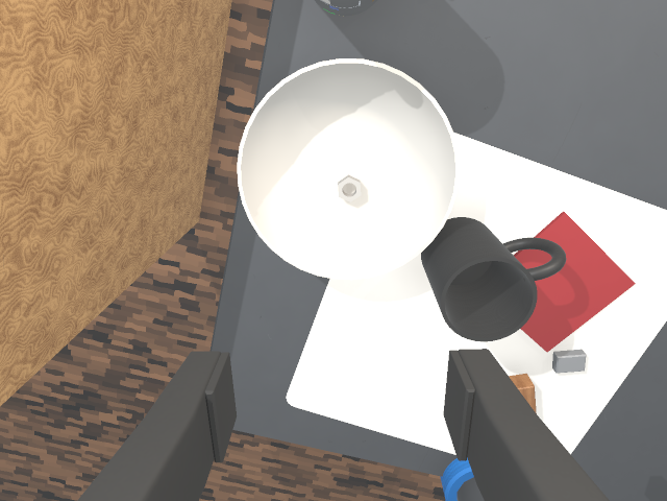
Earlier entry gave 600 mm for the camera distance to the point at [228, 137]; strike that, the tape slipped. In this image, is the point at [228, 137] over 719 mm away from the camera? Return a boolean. true
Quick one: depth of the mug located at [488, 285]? 394 mm
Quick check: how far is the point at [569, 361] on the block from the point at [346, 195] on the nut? 279 mm
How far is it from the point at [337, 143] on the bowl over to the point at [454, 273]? 149 mm
